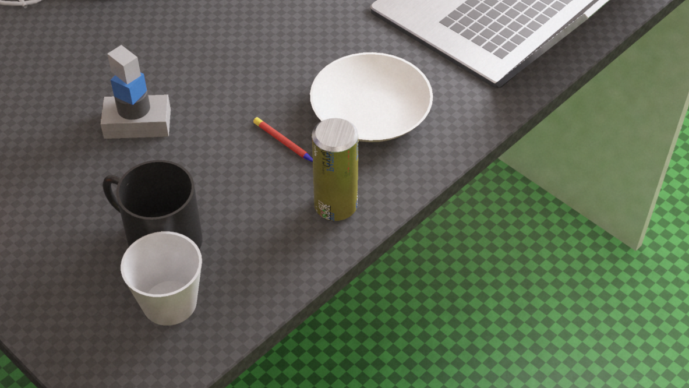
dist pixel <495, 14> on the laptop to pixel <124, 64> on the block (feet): 1.8
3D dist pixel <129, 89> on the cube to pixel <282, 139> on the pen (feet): 0.7
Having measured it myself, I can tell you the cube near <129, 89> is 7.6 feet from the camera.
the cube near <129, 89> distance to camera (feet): 7.6
